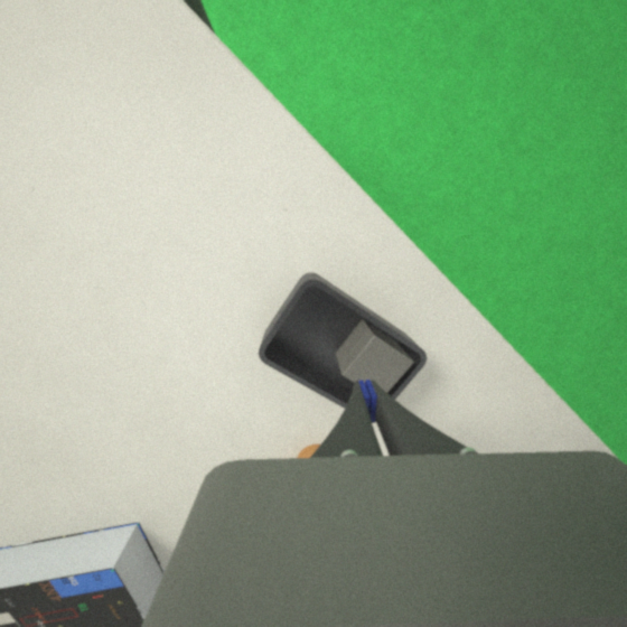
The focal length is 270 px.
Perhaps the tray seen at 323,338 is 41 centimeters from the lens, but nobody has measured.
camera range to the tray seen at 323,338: 19.5 centimeters
